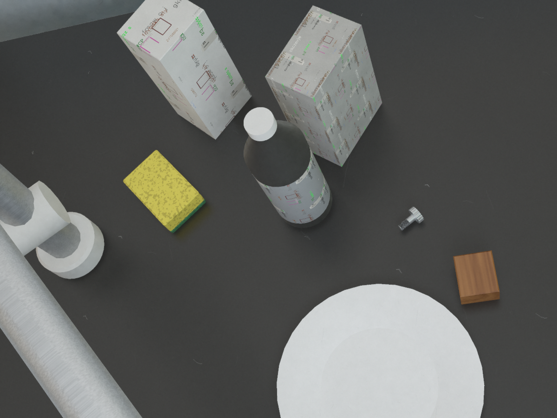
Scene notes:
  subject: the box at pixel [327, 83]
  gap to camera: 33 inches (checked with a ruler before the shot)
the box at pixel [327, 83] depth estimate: 33 inches.
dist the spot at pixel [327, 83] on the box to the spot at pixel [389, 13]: 10 inches.
